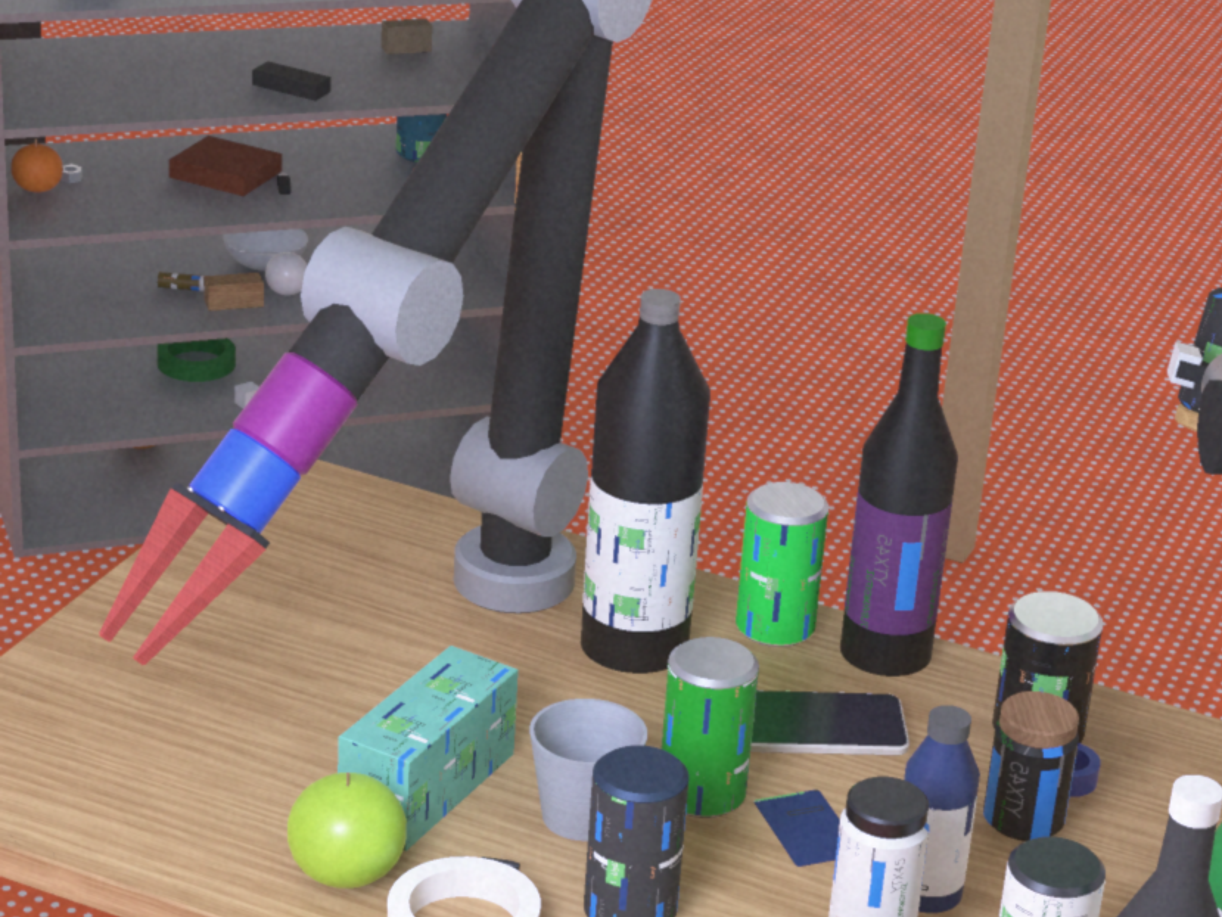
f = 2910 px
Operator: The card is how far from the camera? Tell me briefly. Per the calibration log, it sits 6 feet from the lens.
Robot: The answer is 6 feet.
